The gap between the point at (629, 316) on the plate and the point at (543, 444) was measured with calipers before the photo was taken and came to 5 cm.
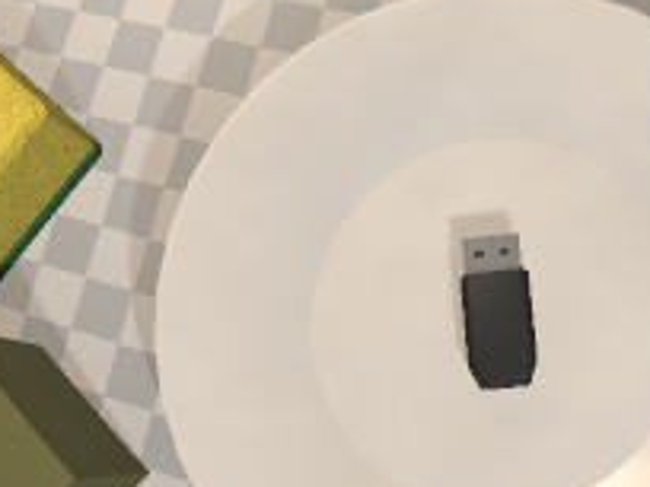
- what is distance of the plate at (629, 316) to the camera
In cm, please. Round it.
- 33 cm.
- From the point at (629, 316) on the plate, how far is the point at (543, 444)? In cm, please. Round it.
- 5 cm.
